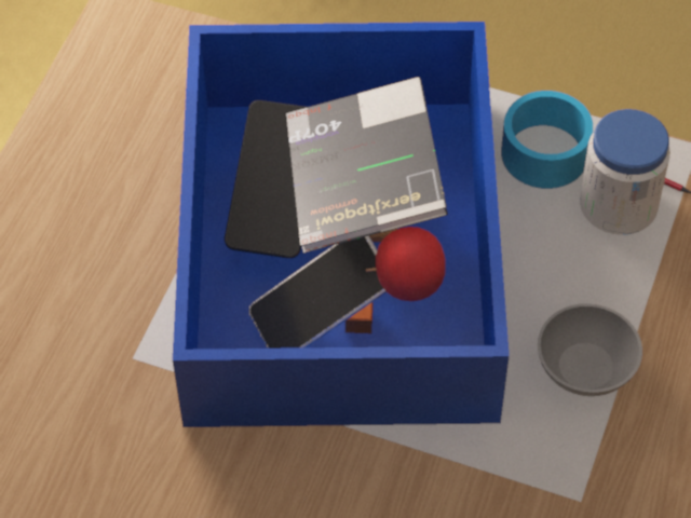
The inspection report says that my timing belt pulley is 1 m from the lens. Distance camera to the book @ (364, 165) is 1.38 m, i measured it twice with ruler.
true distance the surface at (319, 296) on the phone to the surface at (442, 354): 0.14 m
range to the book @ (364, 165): 1.38 m
